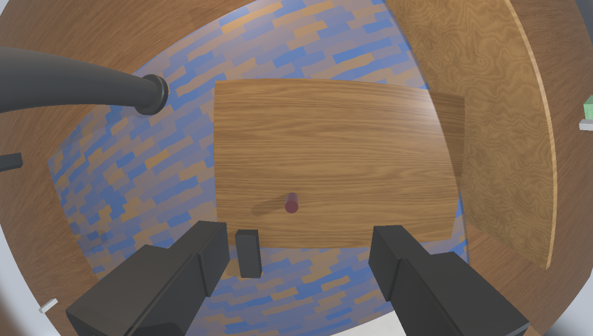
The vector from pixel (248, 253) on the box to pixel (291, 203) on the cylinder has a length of 5.8 in.
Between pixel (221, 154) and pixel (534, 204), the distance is 28.3 in.
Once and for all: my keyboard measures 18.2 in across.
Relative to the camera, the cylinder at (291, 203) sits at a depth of 15.6 in.
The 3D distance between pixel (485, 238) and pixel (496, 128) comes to 50.8 in.
